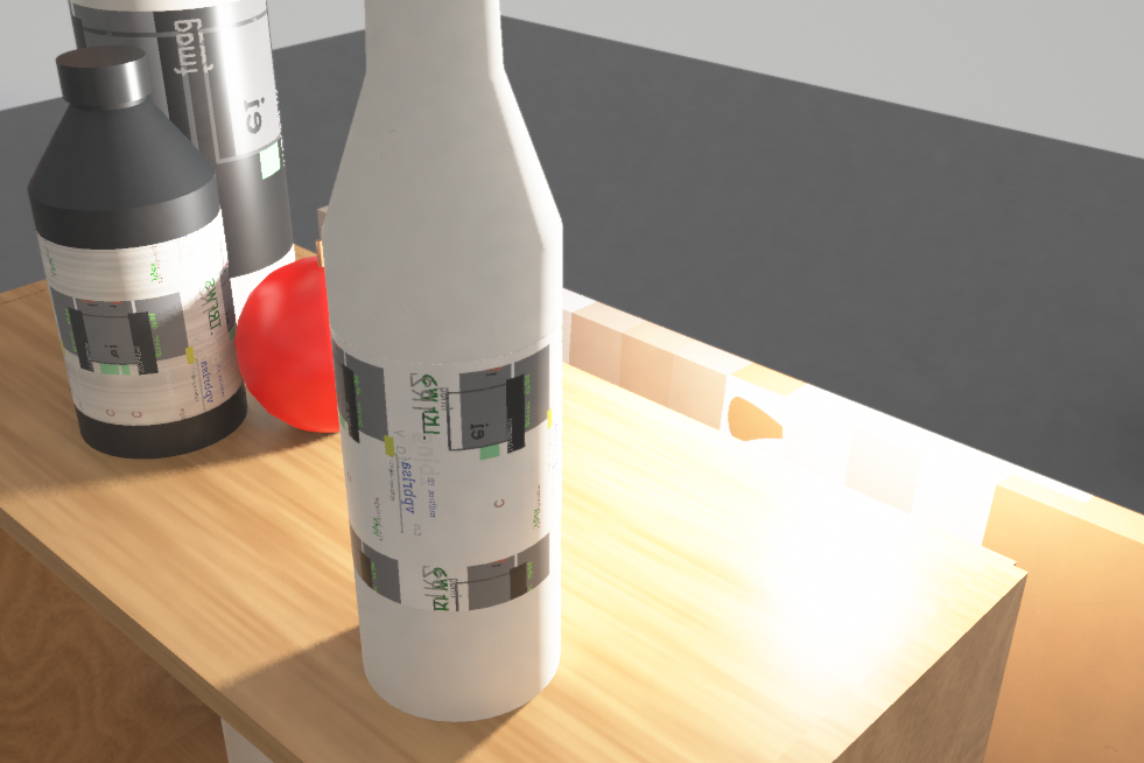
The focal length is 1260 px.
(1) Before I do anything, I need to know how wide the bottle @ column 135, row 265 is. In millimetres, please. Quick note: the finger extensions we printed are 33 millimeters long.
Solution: approx. 64 millimeters
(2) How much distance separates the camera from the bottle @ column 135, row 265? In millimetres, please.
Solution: approx. 443 millimeters
